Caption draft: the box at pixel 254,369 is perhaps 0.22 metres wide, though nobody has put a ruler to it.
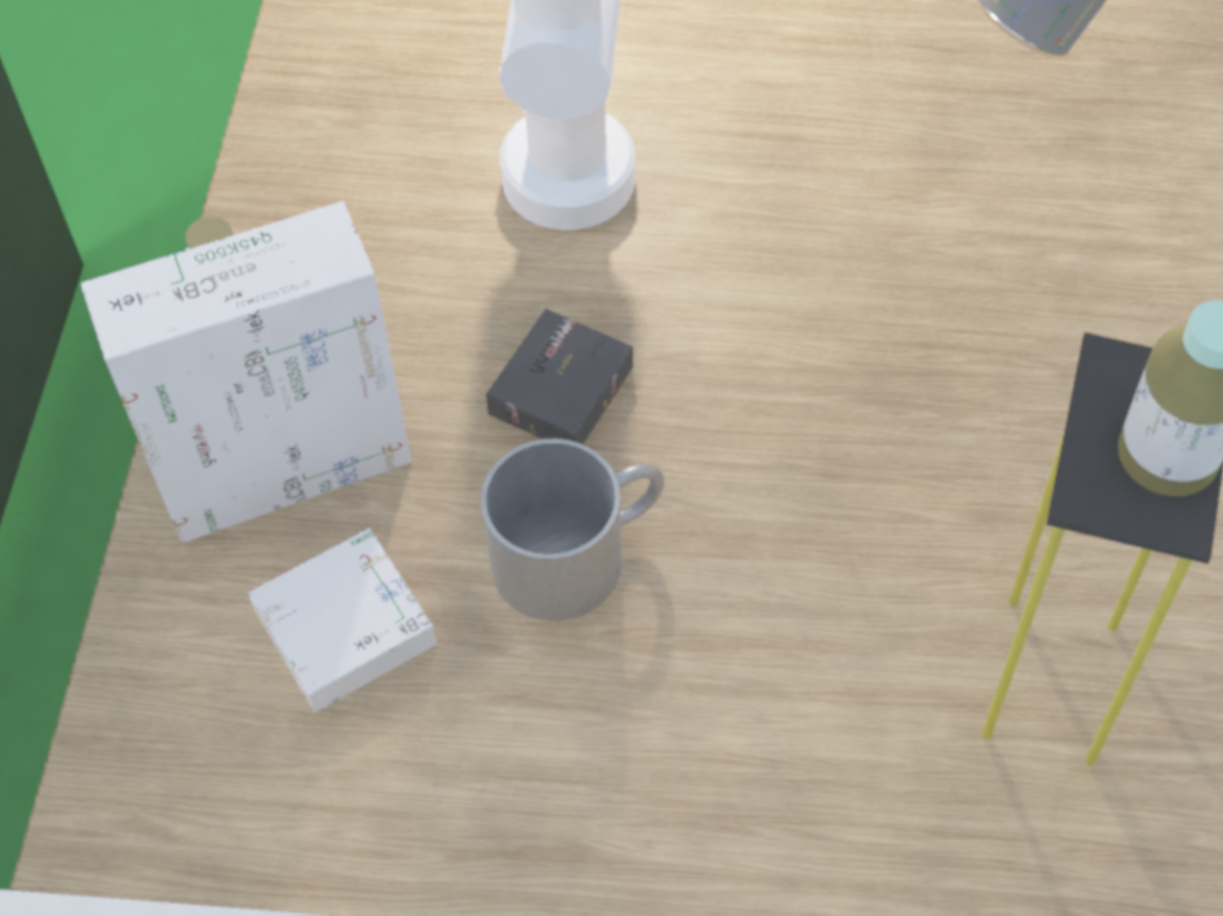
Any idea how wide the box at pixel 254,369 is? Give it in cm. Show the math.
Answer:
Depth: about 117.2 cm
Edge pixels: (127, 414), (385, 331)
Span in the image = sqrt((385 - 127)^2 + (414 - 331)^2) = 271 px
Focal length: about 1920 px
True span = depth * span in the image / focal length = 117.2 * 271 / 1920 = 16.5 cm
